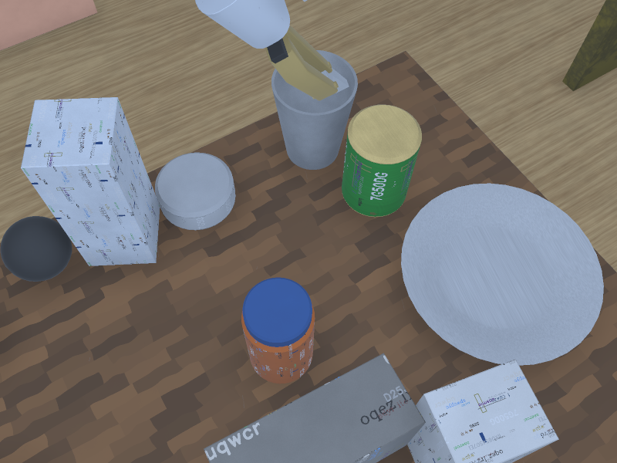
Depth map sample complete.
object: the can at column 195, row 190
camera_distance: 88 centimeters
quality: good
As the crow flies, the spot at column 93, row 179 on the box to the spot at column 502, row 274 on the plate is 56.1 centimeters.
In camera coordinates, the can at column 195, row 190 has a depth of 88 centimeters.
